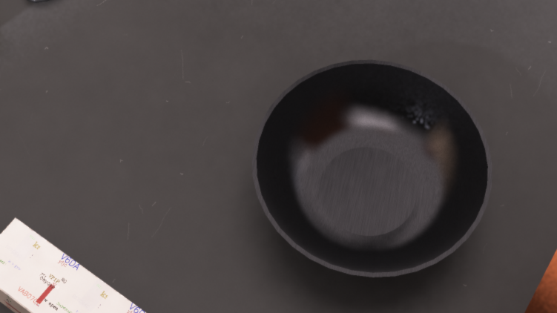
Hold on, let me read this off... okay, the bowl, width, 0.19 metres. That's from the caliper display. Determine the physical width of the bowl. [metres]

It's 0.19 metres.

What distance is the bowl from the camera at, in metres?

The camera is 0.997 metres from the bowl.

